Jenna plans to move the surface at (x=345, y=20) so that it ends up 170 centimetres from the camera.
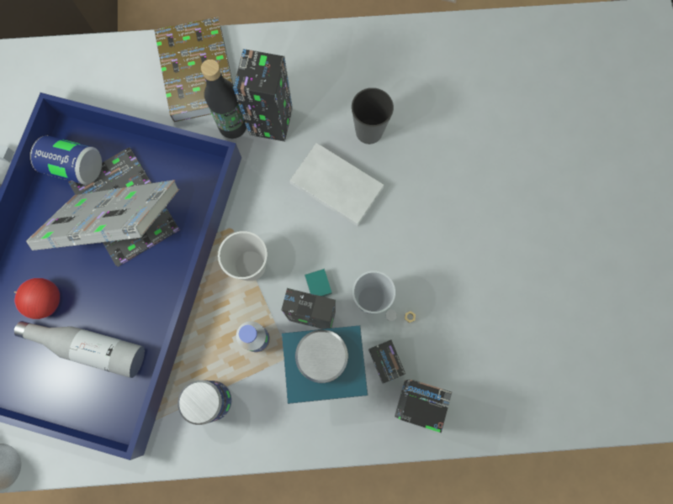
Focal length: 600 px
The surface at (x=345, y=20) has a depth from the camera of 129.2 centimetres.
